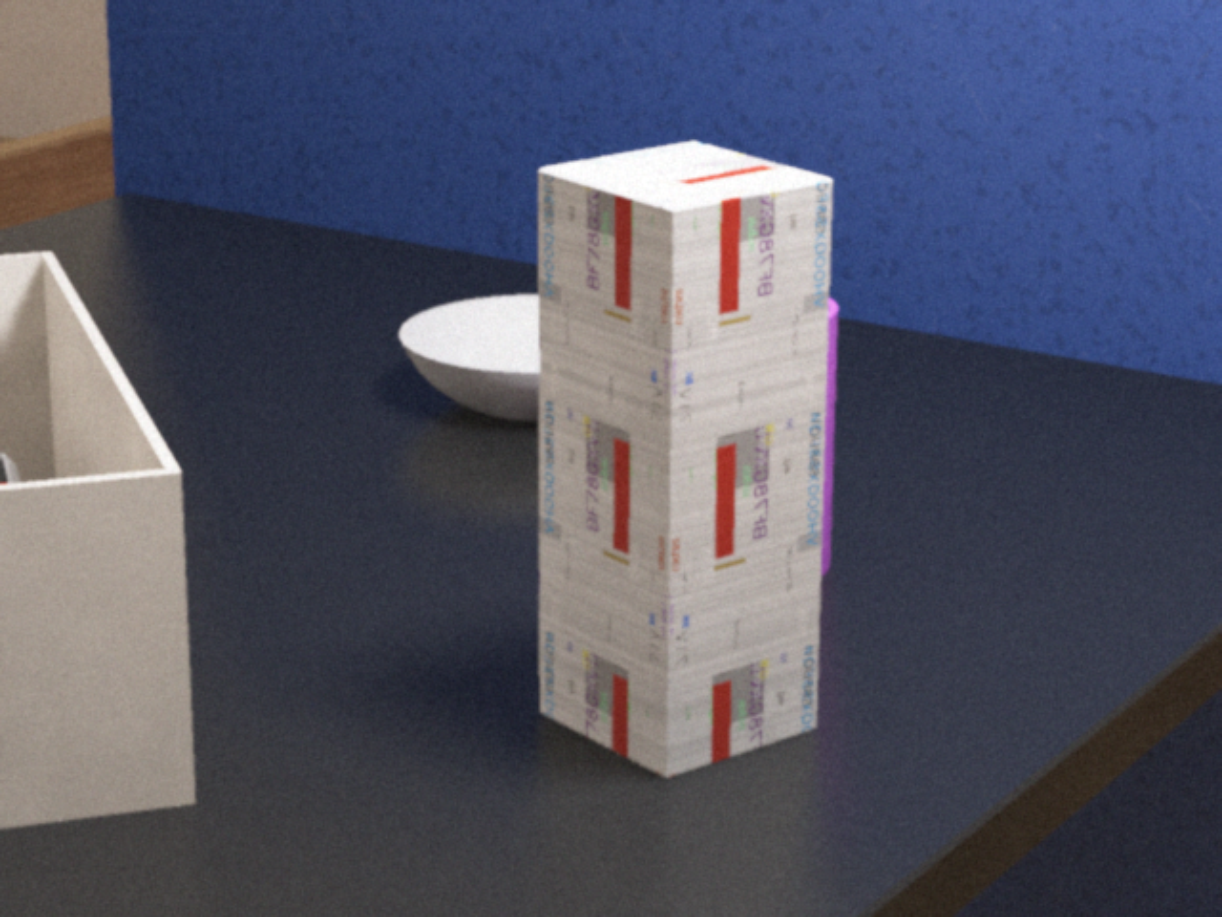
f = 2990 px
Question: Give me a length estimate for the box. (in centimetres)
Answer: I'd say 22.2 cm.

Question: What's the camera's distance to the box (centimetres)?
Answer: Approximately 101 cm.

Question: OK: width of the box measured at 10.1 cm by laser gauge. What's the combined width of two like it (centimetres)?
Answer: That comes to 20.2 cm.

